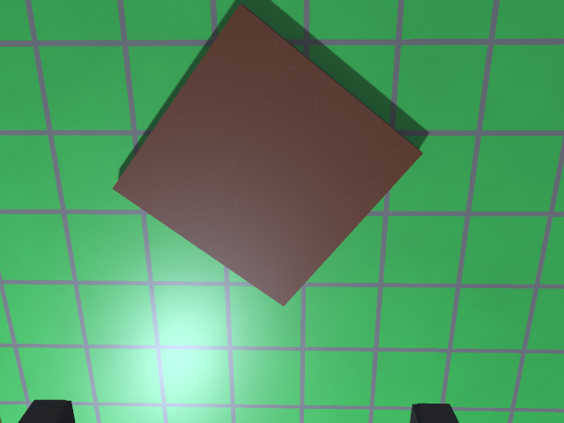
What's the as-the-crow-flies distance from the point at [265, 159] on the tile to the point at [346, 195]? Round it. 4 cm
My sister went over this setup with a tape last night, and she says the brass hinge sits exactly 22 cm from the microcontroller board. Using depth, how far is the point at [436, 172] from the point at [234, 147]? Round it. 10 cm
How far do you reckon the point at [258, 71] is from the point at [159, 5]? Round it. 5 cm
